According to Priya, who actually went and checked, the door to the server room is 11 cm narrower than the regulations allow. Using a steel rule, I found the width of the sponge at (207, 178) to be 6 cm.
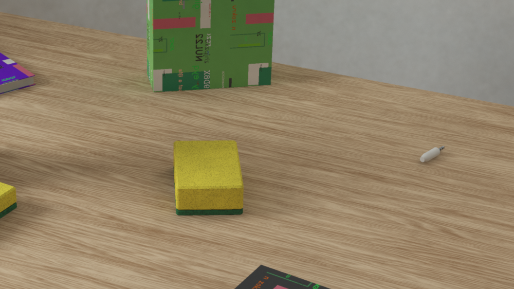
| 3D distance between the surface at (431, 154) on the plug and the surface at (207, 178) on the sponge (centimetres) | 23 |
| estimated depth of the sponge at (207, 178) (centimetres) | 106 |
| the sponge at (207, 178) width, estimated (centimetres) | 6 |
